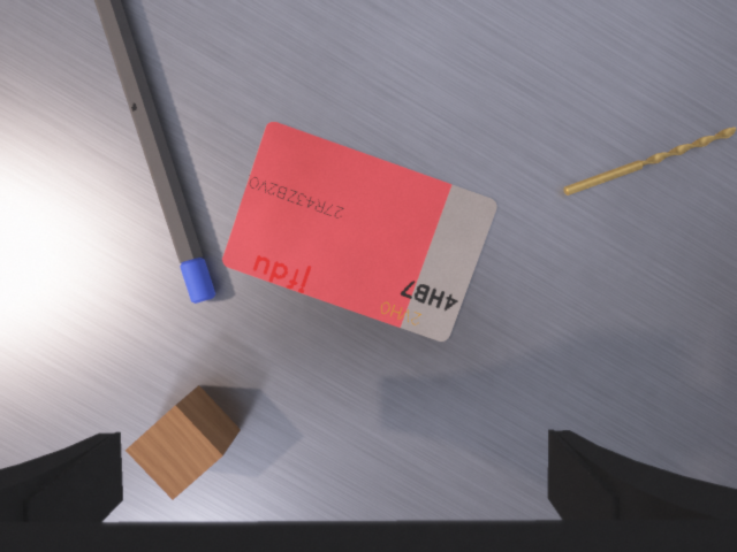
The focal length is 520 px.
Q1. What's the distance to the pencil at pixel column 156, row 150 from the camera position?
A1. Seen from the camera, the pencil at pixel column 156, row 150 lies at a depth of 174 mm.

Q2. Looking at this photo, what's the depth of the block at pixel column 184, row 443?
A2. Relative to the camera, the block at pixel column 184, row 443 sits at a depth of 167 mm.

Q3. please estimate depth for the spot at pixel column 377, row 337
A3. The z-distance from the camera to the spot at pixel column 377, row 337 is 187 mm.

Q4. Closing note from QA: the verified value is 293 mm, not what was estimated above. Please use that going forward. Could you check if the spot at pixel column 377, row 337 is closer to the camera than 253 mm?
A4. nope

